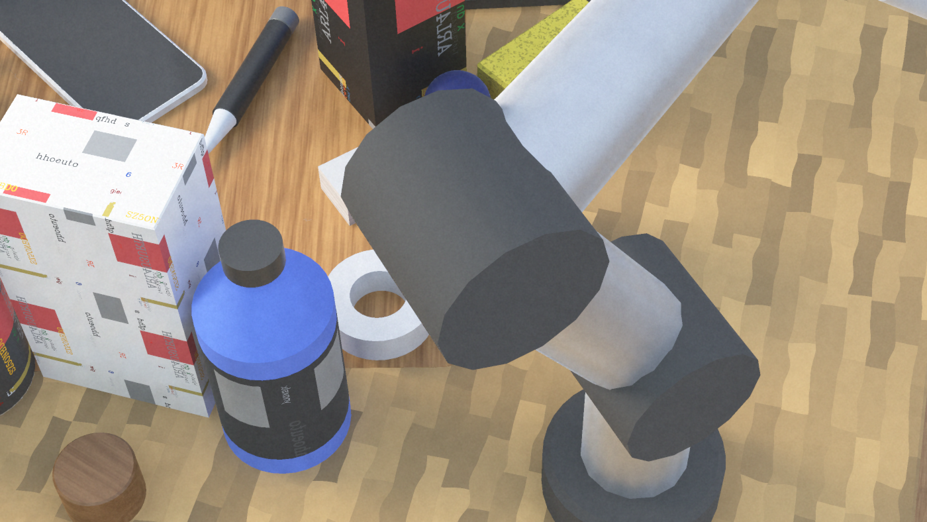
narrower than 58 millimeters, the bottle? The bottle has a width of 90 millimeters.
no
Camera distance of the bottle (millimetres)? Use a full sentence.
The camera is separated from the bottle by 1014 millimeters.
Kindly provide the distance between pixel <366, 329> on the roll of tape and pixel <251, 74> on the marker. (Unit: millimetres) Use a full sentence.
Measured in 3D, the distance from pixel <366, 329> on the roll of tape to pixel <251, 74> on the marker is 281 millimeters.
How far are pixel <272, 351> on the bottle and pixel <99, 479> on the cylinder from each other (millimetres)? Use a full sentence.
A string stretched from pixel <272, 351> on the bottle to pixel <99, 479> on the cylinder would measure 171 millimeters.
